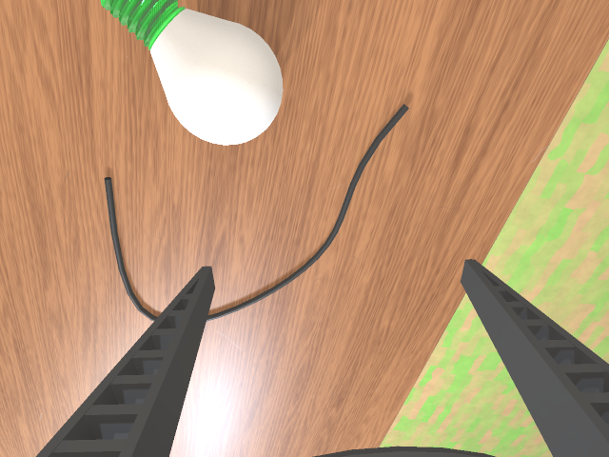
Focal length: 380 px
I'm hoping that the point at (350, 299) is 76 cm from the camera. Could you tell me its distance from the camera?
The camera is 30.2 cm from the point at (350, 299).
